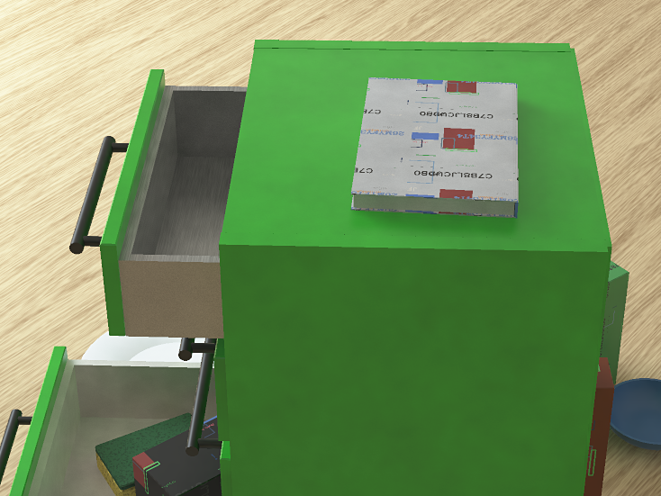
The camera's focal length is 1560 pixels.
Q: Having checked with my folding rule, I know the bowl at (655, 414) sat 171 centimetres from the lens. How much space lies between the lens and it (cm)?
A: 171 centimetres
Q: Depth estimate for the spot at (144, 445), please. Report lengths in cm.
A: 146.2 centimetres
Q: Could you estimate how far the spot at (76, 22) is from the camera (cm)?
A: 250.6 centimetres
